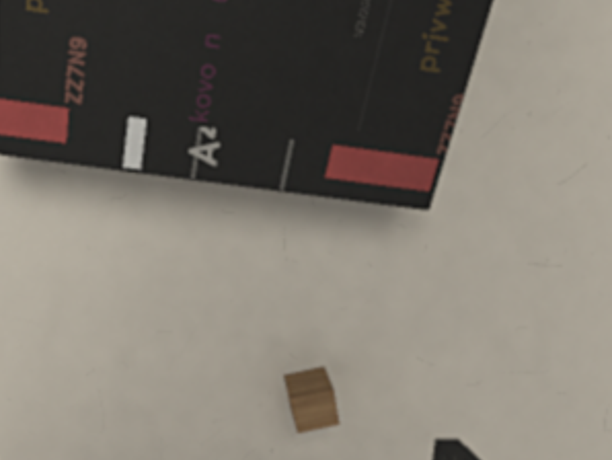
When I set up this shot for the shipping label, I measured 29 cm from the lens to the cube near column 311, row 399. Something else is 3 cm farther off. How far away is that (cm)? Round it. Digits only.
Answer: 32
